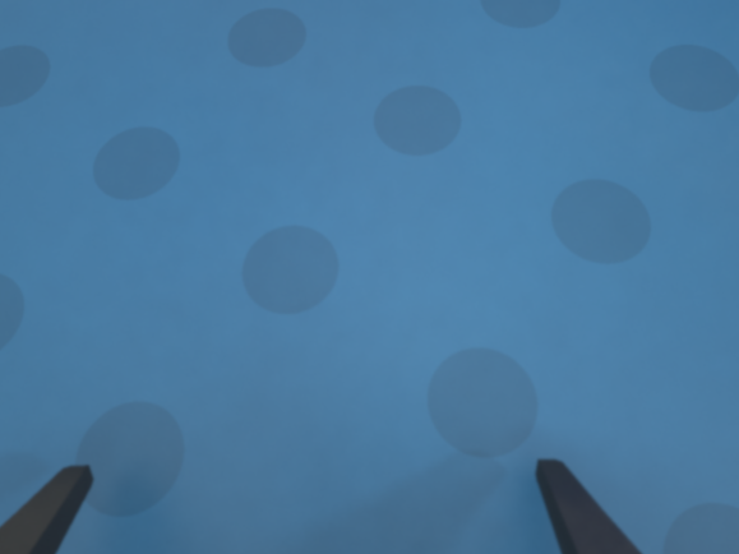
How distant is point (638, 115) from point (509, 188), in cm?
3.9 centimetres
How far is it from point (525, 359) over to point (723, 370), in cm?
3.9 centimetres
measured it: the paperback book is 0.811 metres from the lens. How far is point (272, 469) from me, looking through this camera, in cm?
10.4 centimetres
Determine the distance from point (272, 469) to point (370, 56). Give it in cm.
10.5 centimetres
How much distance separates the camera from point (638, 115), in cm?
13.2 centimetres
